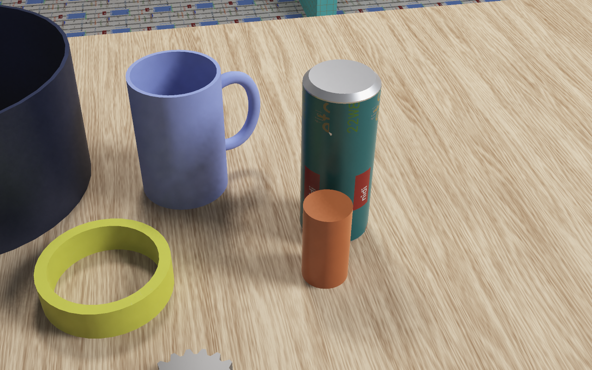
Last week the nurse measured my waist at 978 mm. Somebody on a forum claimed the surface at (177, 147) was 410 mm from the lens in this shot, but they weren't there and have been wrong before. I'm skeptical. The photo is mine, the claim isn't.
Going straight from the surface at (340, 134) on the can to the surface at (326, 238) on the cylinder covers 70 mm.
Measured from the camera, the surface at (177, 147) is 529 mm away.
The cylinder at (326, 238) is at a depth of 472 mm.
